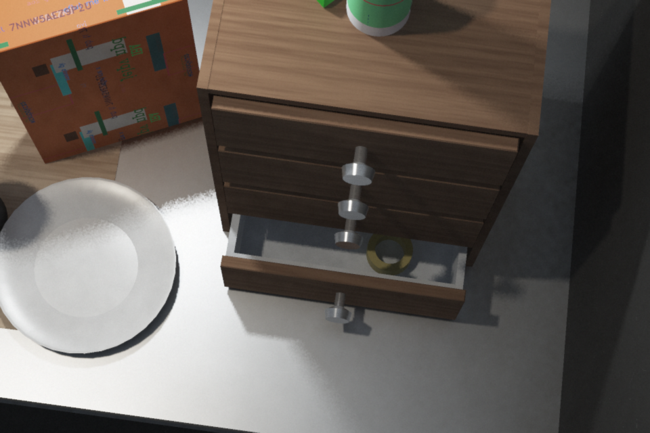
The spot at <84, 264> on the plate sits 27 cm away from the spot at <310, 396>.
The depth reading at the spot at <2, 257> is 126 cm.
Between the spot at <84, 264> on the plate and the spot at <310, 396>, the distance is 27 cm.
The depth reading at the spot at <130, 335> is 124 cm.
